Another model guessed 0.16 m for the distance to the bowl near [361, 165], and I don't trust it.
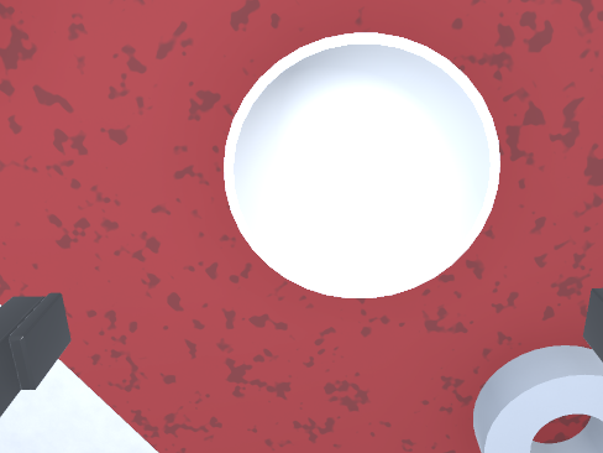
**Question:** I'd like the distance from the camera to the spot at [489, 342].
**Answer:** 0.23 m

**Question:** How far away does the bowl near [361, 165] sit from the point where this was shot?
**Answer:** 0.2 m

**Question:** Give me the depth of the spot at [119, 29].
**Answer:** 0.19 m

